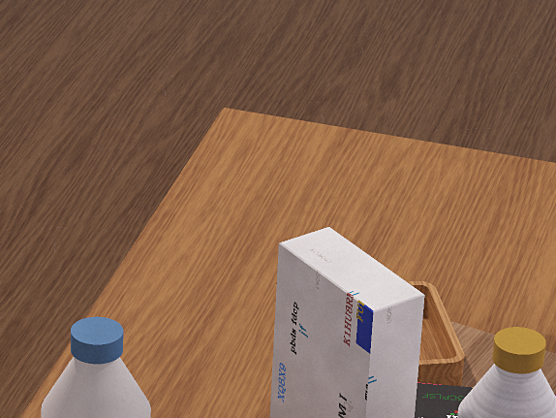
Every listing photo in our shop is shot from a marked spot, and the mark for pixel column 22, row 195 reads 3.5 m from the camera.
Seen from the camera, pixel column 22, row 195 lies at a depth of 3.5 m.
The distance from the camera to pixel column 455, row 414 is 1.65 m.
